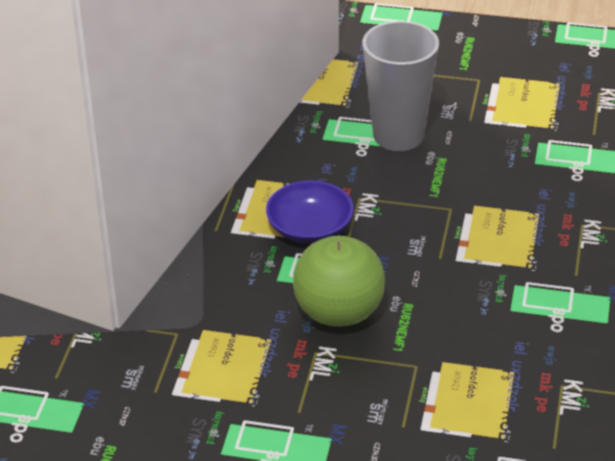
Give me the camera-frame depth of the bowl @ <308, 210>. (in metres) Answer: 1.62 m.
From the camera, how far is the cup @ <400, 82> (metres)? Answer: 1.63 m.
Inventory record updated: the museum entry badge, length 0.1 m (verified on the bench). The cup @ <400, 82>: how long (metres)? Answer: 0.13 m.
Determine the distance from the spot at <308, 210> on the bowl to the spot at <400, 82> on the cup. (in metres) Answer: 0.15 m.
